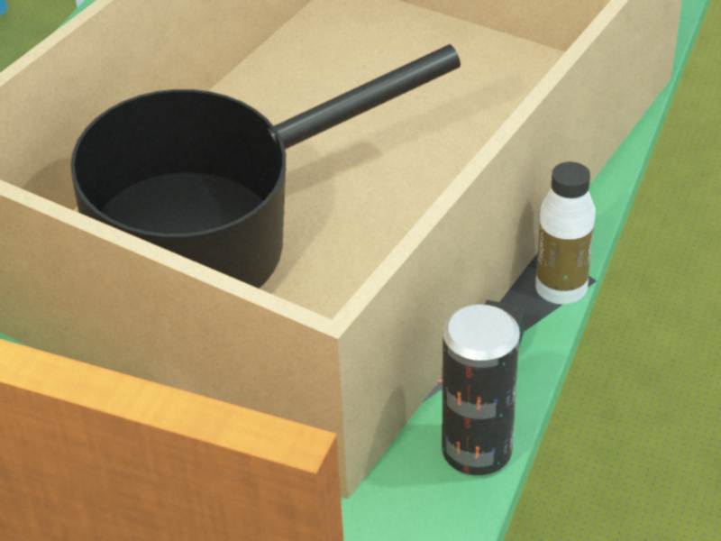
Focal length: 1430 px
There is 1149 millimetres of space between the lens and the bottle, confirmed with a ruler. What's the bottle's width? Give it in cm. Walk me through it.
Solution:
Depth ≈ 114.9 cm (given)
Edge pixels: (539, 230), (592, 235)
Span in the image = √((592 − 539)² + (235 − 230)²) = 53 px
True span = depth × span in the image / focal length = 114.9 × 53 / 1430 = 4.3 cm
